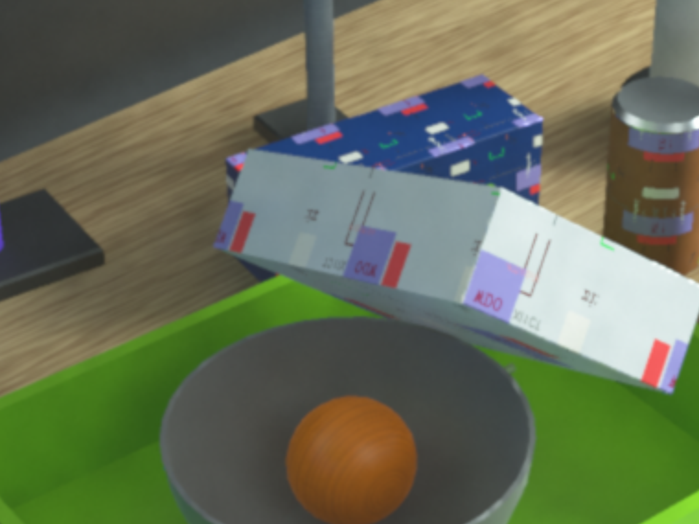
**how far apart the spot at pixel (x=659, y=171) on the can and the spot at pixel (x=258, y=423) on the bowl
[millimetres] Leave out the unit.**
310

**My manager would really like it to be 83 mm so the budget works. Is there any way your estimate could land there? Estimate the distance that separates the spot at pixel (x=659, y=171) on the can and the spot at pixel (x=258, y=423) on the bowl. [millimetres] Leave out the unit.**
310

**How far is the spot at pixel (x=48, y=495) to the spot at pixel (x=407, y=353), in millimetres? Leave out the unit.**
219

